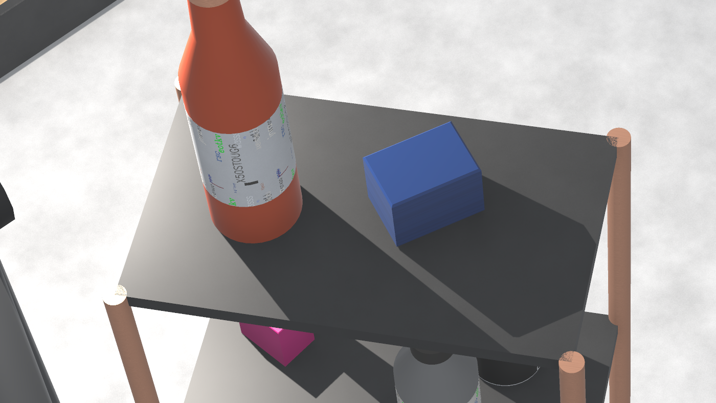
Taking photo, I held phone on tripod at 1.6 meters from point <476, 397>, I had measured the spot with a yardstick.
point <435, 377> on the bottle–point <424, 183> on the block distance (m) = 0.15
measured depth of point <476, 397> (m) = 1.6
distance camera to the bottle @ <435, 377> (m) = 1.57
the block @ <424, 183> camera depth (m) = 1.48
